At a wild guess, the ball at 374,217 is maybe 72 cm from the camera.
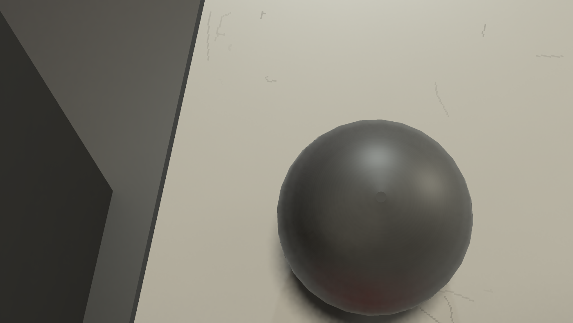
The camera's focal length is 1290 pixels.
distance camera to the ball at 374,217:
41 cm
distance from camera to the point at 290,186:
43 cm
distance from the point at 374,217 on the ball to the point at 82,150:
85 cm
